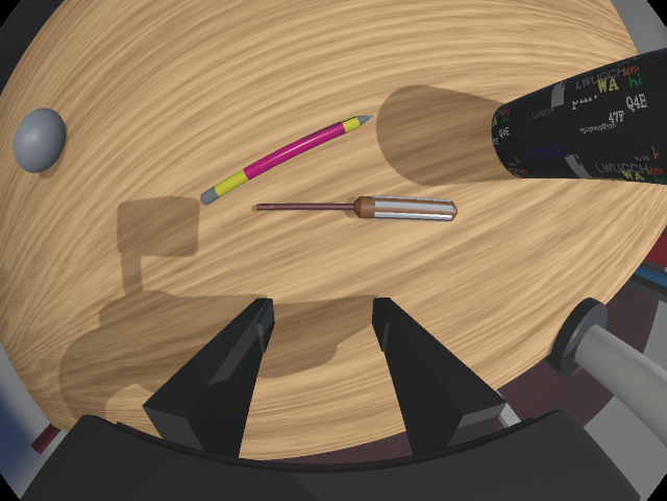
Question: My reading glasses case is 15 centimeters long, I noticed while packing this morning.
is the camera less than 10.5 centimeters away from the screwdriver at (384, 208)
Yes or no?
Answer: No

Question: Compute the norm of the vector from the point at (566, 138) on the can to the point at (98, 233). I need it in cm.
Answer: Around 29.9 centimeters

